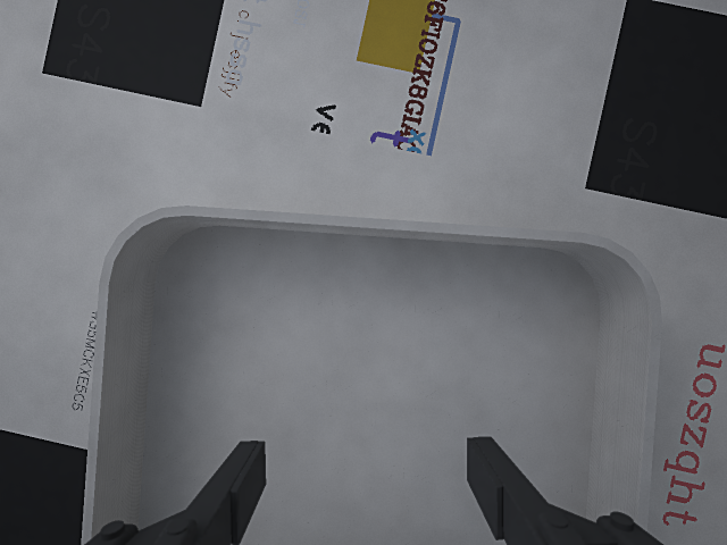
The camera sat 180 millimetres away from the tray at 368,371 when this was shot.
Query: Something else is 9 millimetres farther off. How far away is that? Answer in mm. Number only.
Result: 189
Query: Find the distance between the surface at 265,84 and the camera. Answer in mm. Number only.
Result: 183
